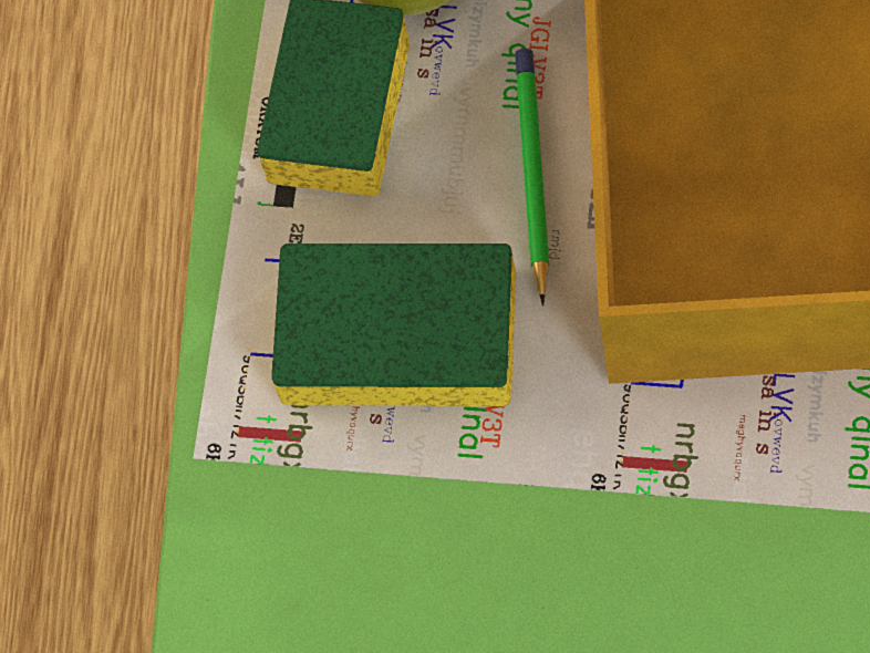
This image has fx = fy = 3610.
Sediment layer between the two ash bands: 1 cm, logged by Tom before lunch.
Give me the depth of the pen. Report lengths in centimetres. Close to 182 cm.
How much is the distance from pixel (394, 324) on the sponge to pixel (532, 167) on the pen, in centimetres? 12 cm or so.
